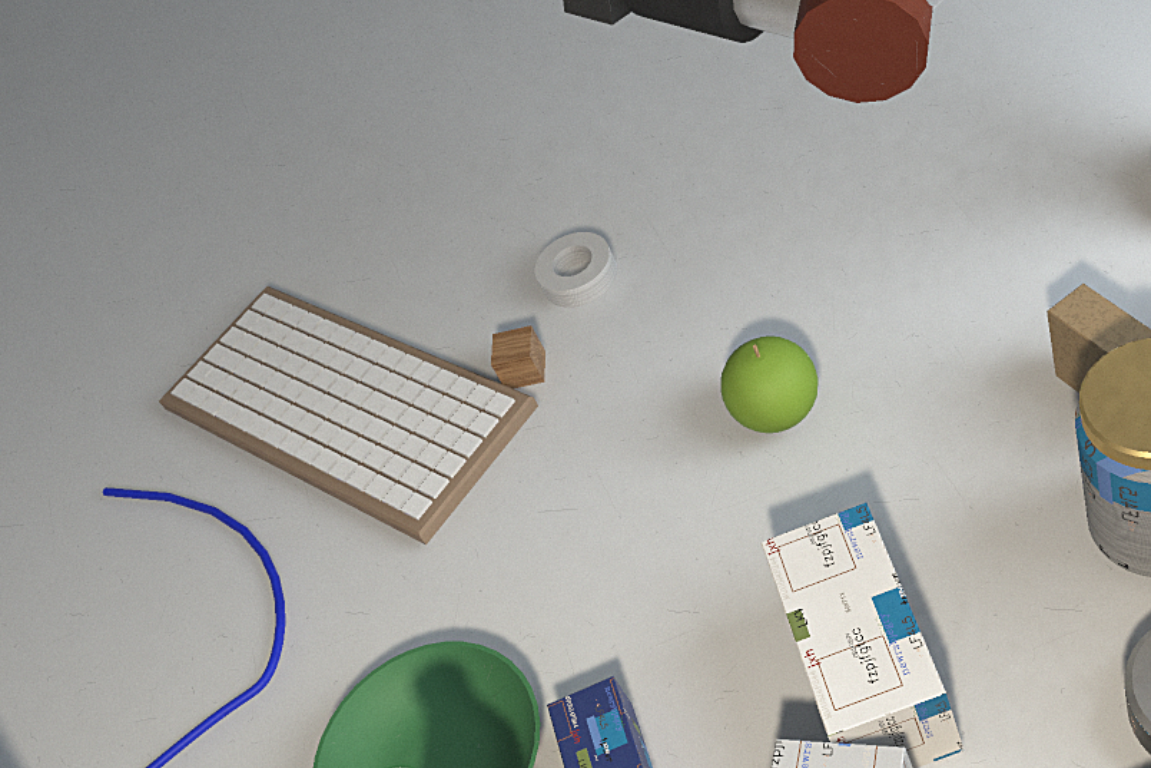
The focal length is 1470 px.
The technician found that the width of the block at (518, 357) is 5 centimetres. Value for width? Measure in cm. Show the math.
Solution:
Actual size: about 5.0 cm, as given
No estimate is needed, so the answer is 5.0 cm.
